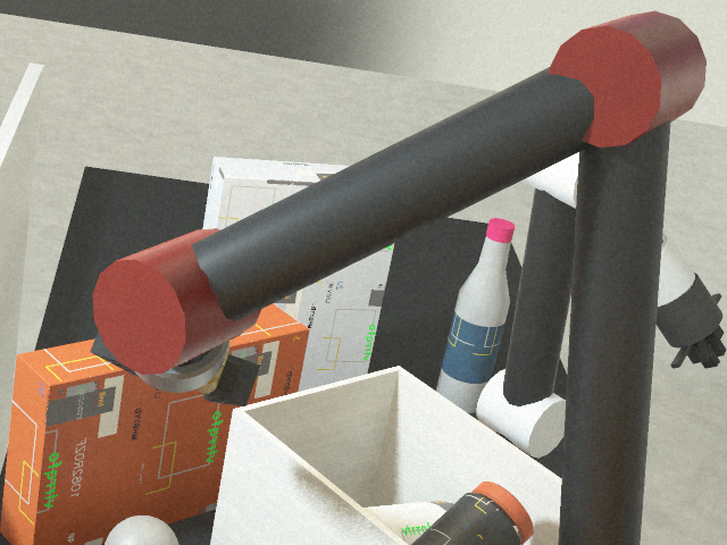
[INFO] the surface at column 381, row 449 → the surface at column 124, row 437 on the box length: 26 cm
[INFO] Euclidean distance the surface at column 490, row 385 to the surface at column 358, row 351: 21 cm
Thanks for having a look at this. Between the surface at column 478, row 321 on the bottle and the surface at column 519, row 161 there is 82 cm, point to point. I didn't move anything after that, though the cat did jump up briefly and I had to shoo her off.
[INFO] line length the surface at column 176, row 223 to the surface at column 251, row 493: 84 cm
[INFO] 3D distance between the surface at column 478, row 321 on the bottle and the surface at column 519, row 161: 82 cm
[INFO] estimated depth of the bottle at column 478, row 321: 163 cm
